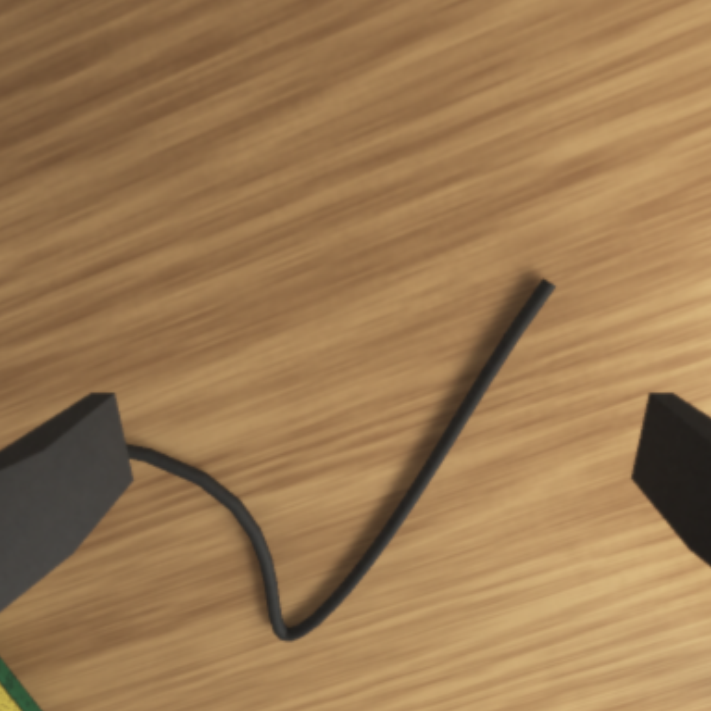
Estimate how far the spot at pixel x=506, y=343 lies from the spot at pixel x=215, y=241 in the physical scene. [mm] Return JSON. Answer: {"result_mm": 121}
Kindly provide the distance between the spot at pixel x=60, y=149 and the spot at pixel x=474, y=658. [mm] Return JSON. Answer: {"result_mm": 294}
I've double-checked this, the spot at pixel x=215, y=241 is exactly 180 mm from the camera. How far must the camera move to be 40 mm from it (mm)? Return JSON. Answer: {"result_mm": 140}
